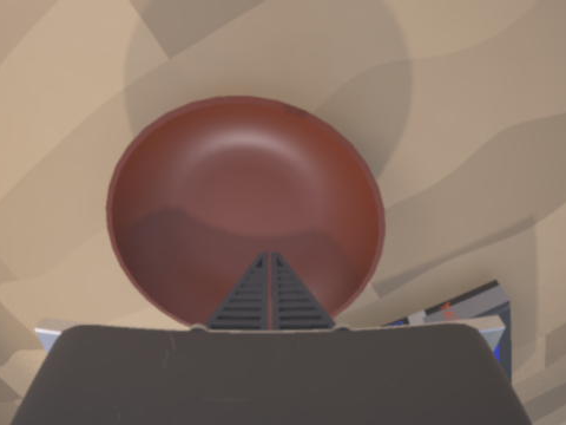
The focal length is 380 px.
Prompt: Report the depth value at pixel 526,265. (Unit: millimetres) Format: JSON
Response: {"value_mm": 203}

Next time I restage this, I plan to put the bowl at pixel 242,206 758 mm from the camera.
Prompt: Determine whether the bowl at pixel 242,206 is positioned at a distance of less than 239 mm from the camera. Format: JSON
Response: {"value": true}

